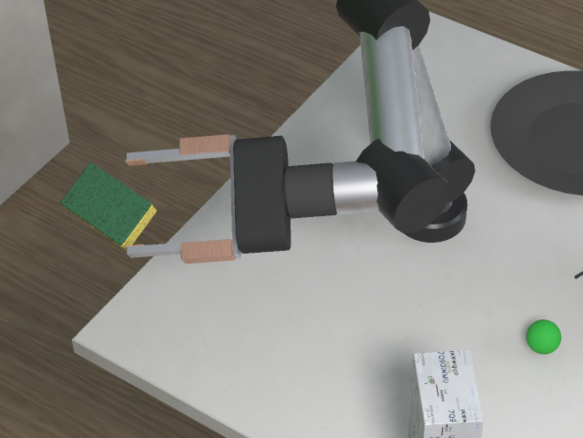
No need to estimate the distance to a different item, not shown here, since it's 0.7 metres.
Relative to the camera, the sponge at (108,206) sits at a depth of 1.57 metres.
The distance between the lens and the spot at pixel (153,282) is 1.86 metres.
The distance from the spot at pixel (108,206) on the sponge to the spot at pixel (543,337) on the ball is 0.55 metres.
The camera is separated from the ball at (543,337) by 1.73 metres.
